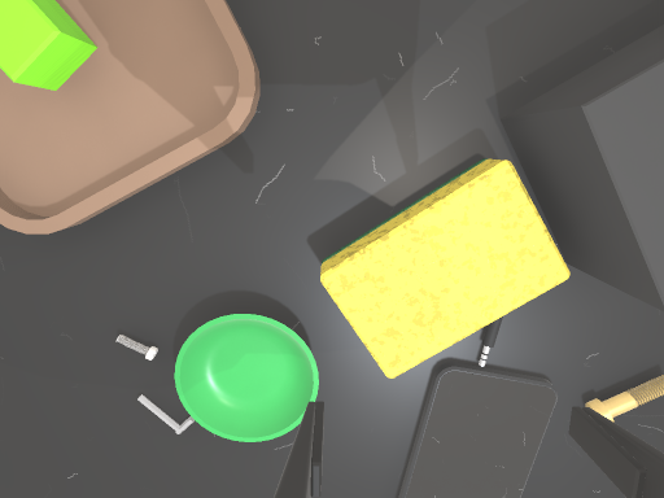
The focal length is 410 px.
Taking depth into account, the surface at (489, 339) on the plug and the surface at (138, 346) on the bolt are 20.6 cm apart.
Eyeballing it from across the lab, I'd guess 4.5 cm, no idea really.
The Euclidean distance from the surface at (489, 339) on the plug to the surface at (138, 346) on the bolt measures 20.6 cm.
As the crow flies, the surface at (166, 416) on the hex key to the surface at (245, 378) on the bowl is 5.8 cm.
